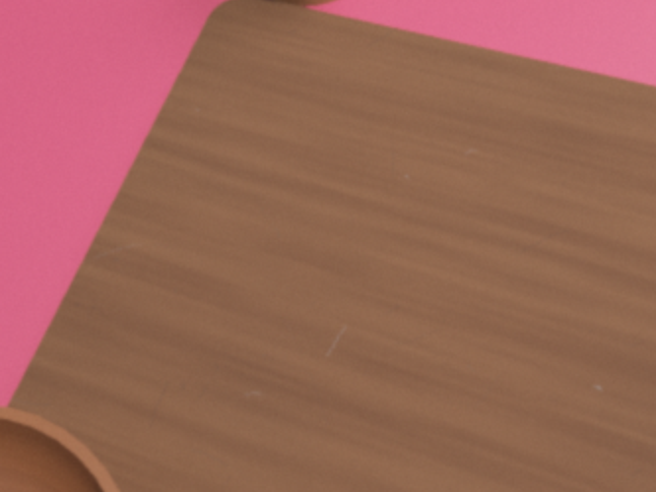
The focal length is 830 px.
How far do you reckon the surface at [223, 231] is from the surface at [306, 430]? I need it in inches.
2.5 inches
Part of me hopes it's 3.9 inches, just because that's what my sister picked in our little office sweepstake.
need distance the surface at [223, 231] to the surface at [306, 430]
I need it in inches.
2.5 inches
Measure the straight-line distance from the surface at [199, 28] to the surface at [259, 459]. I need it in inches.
5.8 inches
